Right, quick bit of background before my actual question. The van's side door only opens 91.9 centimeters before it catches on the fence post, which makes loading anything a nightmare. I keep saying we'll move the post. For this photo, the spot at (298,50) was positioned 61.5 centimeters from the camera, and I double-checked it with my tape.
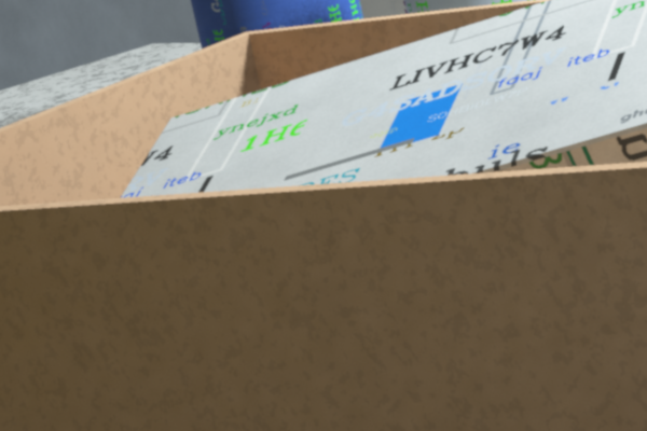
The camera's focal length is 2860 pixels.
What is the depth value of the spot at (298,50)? 61.5 centimeters
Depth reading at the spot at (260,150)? 51 centimeters
